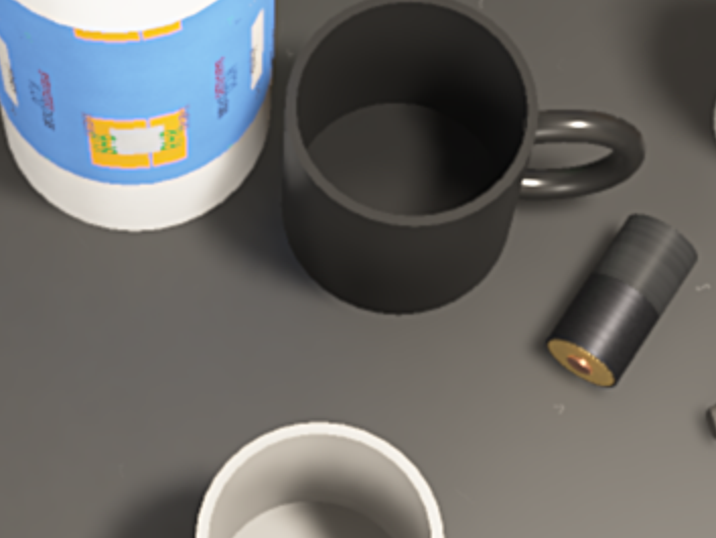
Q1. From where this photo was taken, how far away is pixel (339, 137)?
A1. 34.9 inches

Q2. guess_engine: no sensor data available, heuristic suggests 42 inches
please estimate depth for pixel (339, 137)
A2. 34.9 inches

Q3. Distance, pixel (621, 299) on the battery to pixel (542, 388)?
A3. 1.6 inches

